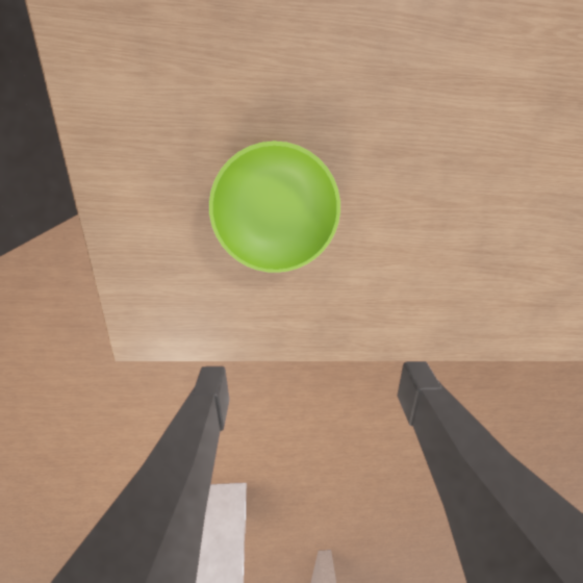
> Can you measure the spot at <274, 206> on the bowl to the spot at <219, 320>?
That's roughly 14.3 cm.
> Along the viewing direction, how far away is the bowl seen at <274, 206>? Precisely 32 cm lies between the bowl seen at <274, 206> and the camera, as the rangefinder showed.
The camera is 32 cm from the bowl seen at <274, 206>.
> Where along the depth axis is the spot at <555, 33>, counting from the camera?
The camera is 27.3 cm from the spot at <555, 33>.
